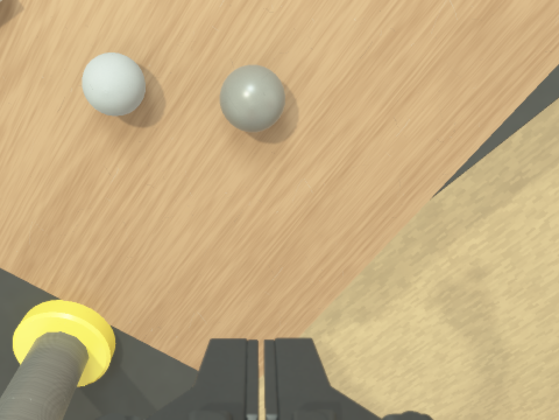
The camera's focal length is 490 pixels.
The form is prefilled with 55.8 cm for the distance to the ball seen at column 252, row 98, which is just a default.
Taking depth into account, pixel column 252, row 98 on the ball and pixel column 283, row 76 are 5.1 cm apart.
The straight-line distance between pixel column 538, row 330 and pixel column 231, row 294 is 157.1 cm.
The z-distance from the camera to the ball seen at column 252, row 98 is 32.1 cm.
